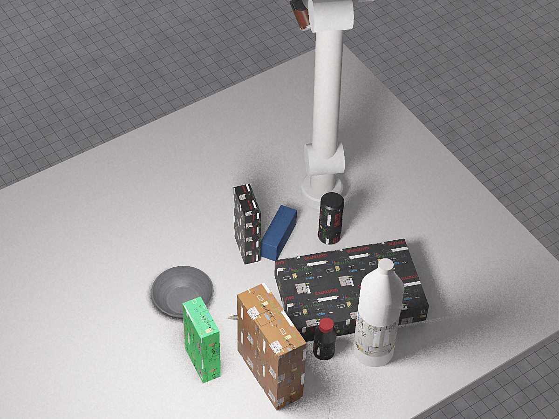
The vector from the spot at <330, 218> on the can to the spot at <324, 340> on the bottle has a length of 1 foot.
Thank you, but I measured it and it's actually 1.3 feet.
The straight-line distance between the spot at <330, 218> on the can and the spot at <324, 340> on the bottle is 1.3 feet.
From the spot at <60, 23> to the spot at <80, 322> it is 8.5 feet.
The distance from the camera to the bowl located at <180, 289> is 11.6 feet.
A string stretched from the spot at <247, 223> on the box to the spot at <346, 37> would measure 8 feet.
